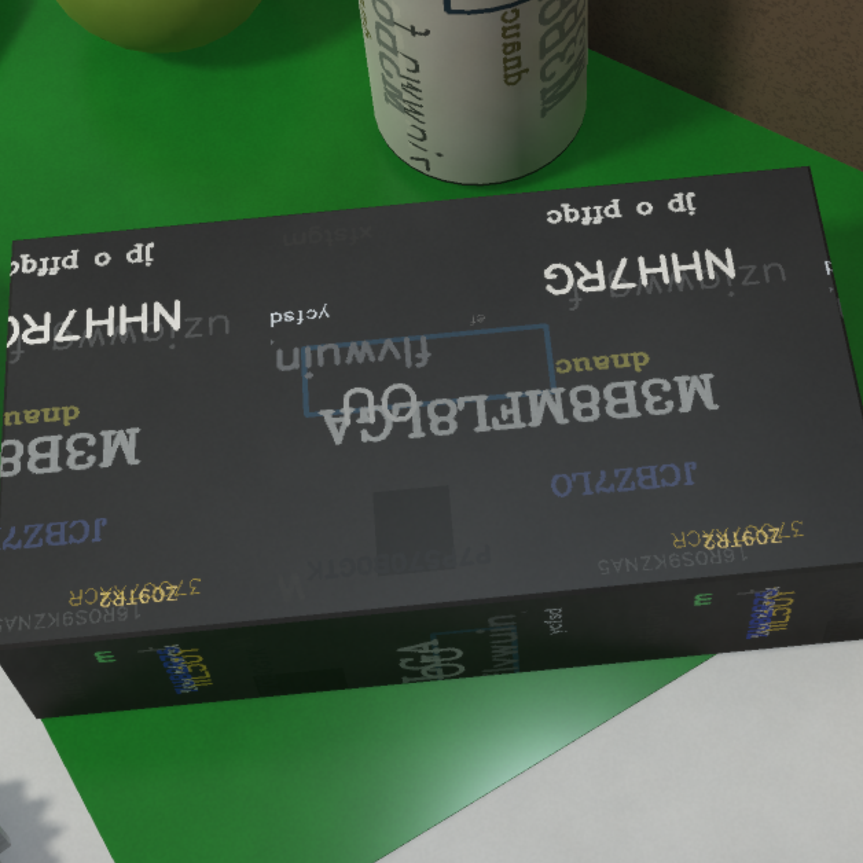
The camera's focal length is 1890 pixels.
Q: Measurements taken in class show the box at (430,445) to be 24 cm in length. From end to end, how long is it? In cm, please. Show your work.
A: Actual span ≈ 24.0 cm (as stated)
No estimate is needed, so the answer is 24.0 cm.
